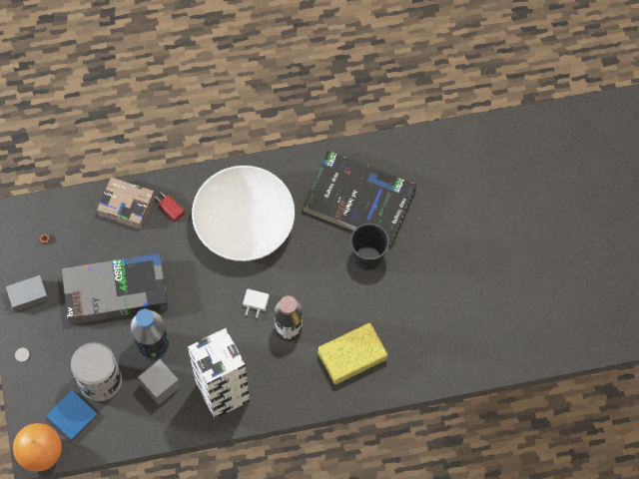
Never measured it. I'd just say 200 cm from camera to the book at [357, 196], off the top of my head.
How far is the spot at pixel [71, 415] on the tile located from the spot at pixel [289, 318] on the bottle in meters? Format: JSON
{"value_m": 0.41}

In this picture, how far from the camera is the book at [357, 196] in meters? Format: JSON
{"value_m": 2.72}

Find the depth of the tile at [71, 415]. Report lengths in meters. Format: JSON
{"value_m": 2.59}

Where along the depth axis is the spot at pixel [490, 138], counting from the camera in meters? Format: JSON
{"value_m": 2.8}

